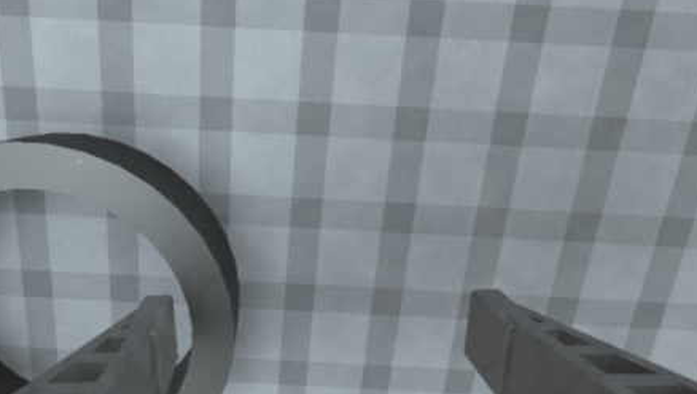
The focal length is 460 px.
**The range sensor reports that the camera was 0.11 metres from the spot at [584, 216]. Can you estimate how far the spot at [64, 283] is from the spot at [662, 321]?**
0.136 metres

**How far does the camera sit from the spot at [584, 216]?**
0.11 metres

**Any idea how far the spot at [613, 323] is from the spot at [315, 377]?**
0.069 metres

